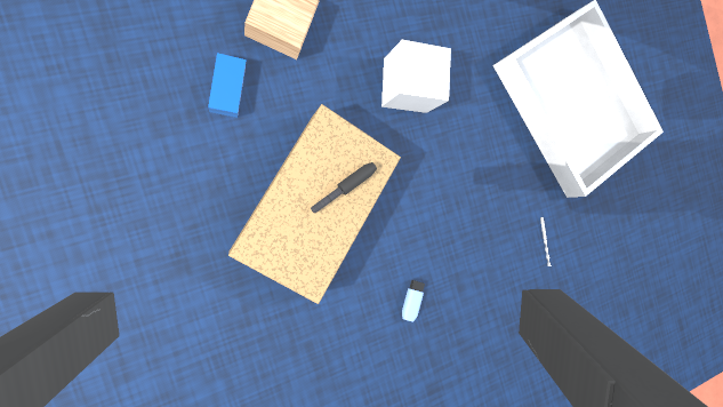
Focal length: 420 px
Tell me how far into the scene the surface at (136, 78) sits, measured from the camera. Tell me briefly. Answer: Roughly 0.355 m.
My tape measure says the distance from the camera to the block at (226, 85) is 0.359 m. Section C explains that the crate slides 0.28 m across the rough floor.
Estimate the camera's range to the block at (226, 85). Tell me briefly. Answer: 0.359 m, as you mentioned.
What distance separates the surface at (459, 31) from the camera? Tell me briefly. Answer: 0.445 m.
